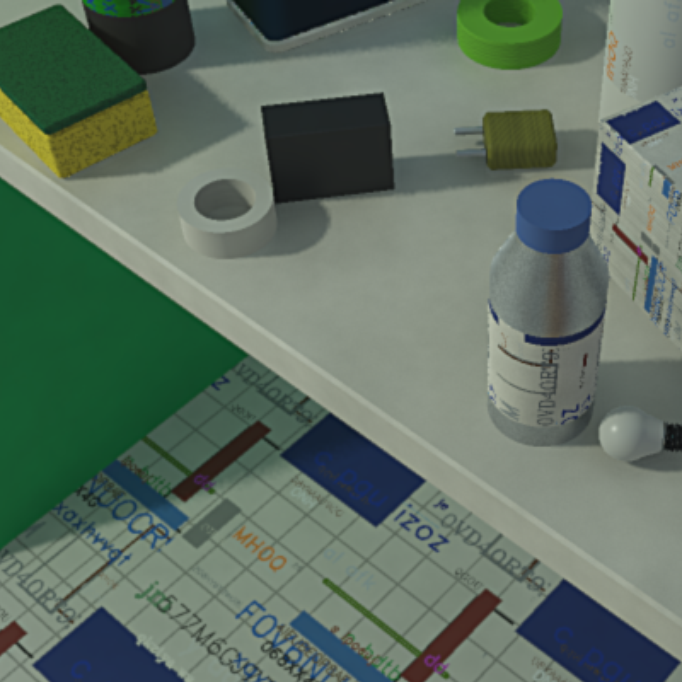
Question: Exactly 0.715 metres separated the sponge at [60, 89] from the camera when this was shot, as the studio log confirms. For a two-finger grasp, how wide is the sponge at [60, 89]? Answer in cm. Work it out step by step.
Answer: Depth = 71.5 cm (your figure)
Endpoints: (15, 132), (103, 44)
Size in the image = sqrt((103 - 15)^2 + (132 - 44)^2) = 124 px
Focal length ≈ 1290 px
True size = depth * size in the image / focal length = 71.5 * 124 / 1290 = 6.9 cm
